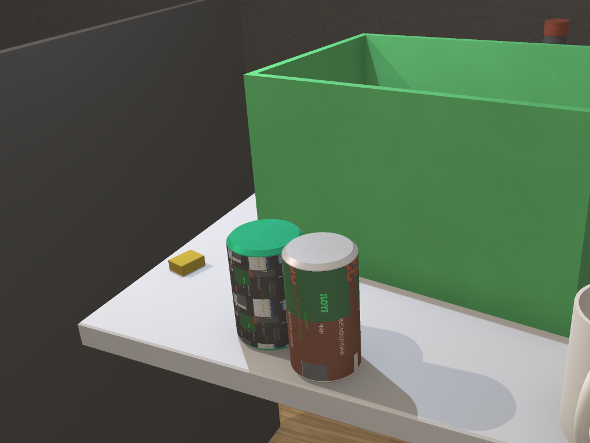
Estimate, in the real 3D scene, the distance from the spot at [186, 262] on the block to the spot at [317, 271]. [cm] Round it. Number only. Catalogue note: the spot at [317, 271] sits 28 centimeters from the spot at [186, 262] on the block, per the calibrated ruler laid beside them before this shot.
28

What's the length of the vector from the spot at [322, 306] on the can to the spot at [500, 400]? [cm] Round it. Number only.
17

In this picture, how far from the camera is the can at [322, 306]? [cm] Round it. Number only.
55

